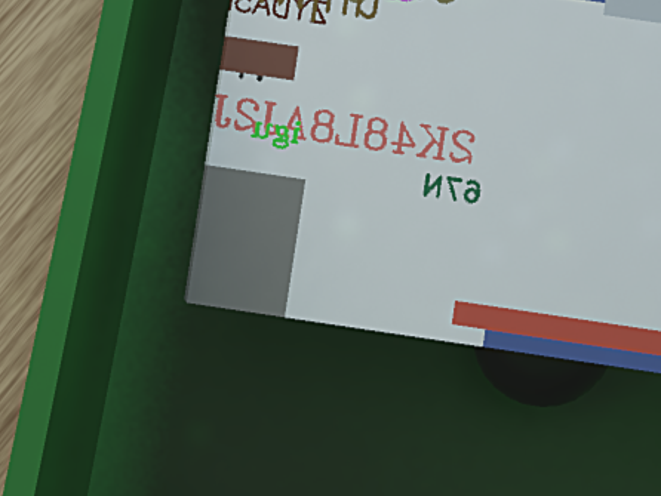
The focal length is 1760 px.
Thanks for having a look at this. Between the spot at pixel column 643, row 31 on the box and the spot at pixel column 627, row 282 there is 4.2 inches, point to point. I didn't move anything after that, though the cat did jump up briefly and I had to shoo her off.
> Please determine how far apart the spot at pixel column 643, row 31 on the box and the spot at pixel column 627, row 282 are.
4.2 inches
